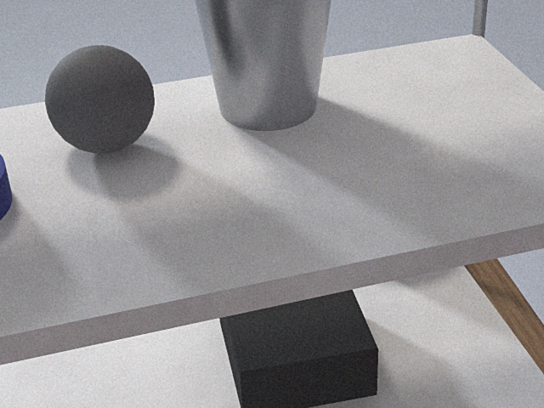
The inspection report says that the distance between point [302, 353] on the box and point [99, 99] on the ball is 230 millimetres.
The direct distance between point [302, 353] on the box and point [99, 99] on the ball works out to 230 millimetres.
